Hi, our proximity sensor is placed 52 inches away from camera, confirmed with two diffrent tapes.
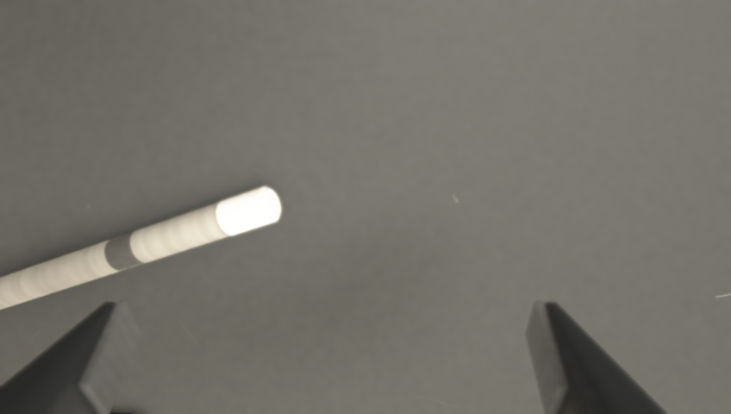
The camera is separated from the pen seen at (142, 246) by 6 inches.
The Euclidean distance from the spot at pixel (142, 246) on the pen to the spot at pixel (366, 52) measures 3 inches.
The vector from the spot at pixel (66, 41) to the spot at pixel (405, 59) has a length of 3 inches.
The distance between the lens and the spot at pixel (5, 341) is 7 inches.
